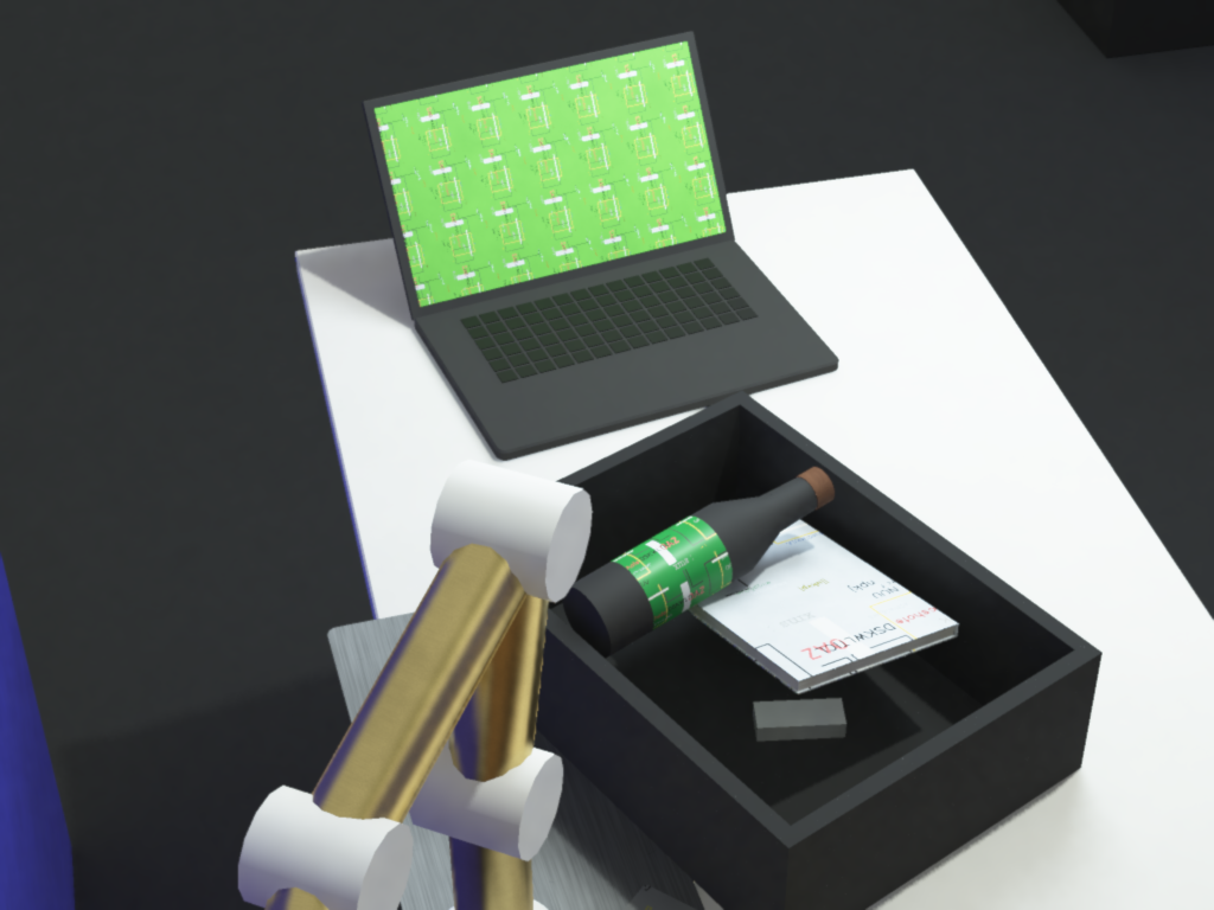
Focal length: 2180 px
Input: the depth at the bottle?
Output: around 1.61 m
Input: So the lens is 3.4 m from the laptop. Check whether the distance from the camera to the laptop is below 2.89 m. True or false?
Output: false
